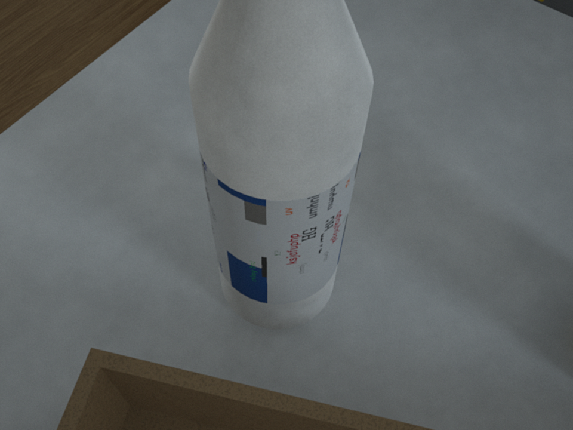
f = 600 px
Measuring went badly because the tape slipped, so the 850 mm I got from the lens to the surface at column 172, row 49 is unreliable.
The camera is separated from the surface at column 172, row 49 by 518 mm.
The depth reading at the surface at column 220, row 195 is 276 mm.
